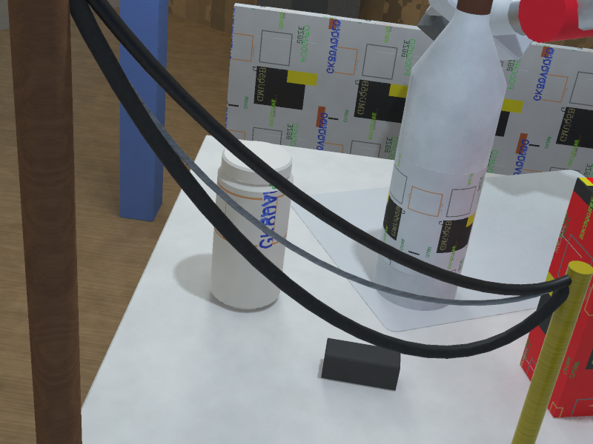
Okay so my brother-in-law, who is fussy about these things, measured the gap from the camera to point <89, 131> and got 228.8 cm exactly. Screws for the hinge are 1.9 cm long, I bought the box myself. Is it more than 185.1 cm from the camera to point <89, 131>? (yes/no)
yes

